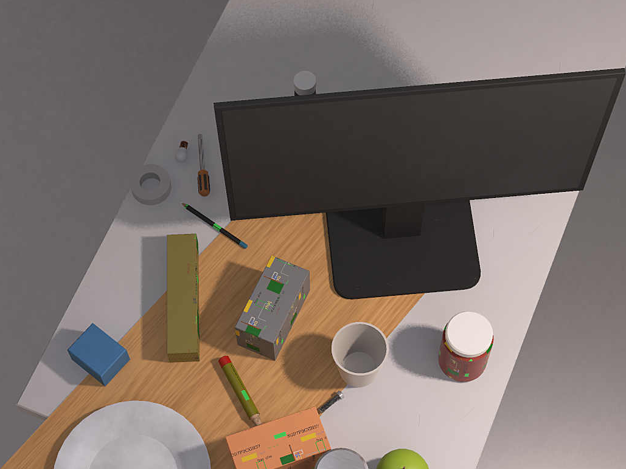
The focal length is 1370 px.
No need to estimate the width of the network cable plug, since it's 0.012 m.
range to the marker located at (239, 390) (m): 2
